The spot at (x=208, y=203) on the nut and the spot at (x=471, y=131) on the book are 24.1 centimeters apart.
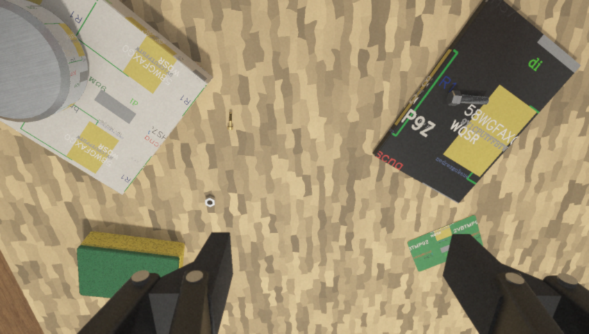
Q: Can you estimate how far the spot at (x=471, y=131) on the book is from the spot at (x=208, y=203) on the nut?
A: 24.1 centimeters.
